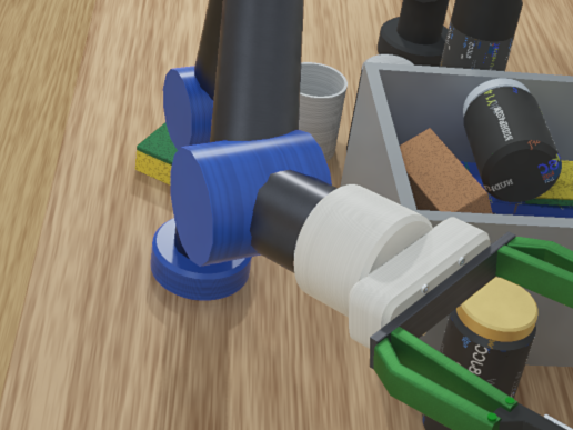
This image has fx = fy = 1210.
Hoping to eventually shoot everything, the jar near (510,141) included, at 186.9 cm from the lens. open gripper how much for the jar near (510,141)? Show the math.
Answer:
Depth ≈ 117.1 cm
Opposite edges: (473, 152), (547, 127)
Size in pixels = √((547 - 473)² + (152 - 127)²) = 78 px
Actual size = depth · size in pixels / focal length = 117.1 · 78 / 1210 = 7.5 cm
